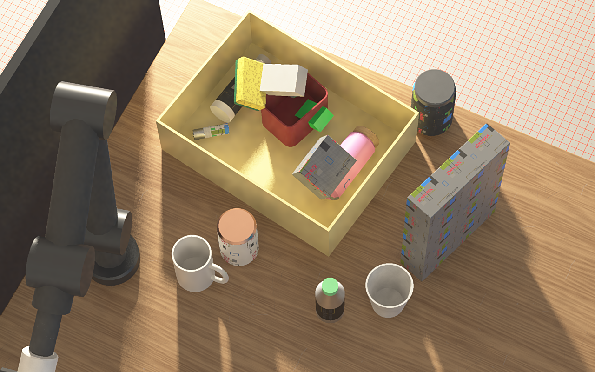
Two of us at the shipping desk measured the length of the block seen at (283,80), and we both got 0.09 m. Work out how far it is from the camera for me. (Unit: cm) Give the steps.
Actual size ≈ 9.0 cm, as given
Edges: (261, 79), (305, 80)
Size in the image = sqrt((305 - 261)^2 + (80 - 79)^2) = 44 px
Focal length ≈ 1620 px
Distance = focal length * actual size / size in the image = 1620 * 9.0 / 44 = 331.4 cm
